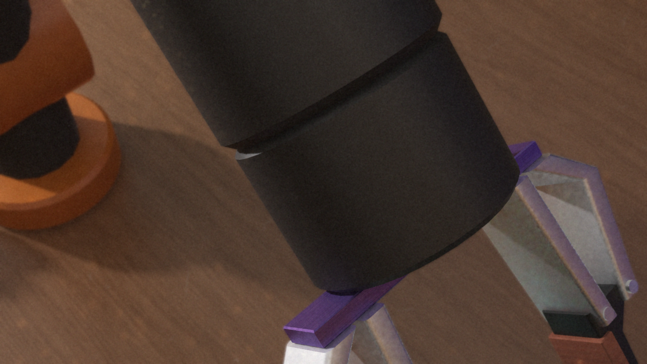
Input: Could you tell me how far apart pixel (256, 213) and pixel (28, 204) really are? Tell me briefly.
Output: Straight-line distance, pixel (256, 213) to pixel (28, 204): 17.7 centimetres.
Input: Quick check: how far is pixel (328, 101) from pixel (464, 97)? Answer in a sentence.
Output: The segment joining pixel (328, 101) and pixel (464, 97) has a length of 4 centimetres.
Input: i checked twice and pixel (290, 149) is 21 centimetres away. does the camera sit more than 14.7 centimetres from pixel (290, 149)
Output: Yes.
